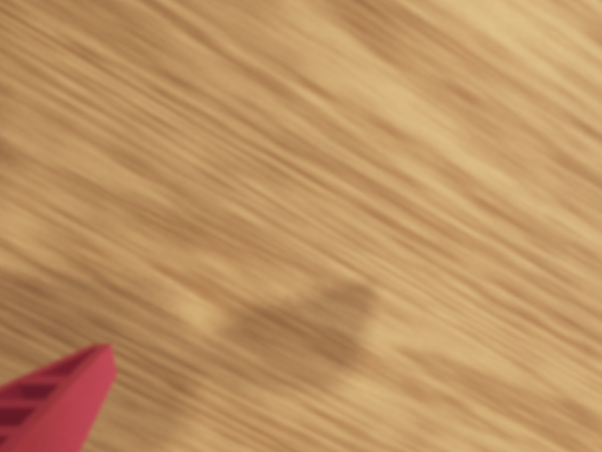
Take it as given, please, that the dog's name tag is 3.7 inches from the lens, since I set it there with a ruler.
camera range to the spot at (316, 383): 8.7 inches
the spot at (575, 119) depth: 6.8 inches
